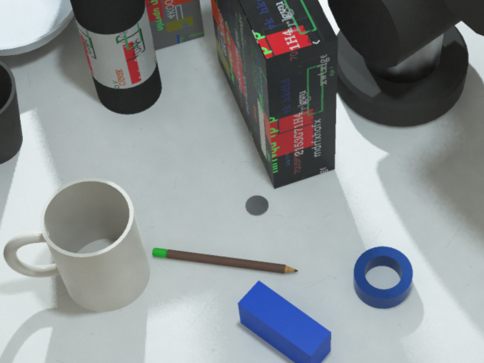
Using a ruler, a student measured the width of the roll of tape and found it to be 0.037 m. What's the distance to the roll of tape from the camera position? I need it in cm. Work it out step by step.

Real size ≈ 3.7 cm (your figure)
Edges: (353, 277), (412, 277)
Size in the image = 412 - 353 = 59 px
Focal length ≈ 1090 px
Distance = focal length × real size / size in the image = 1090 × 3.7 / 59 = 68.4 cm
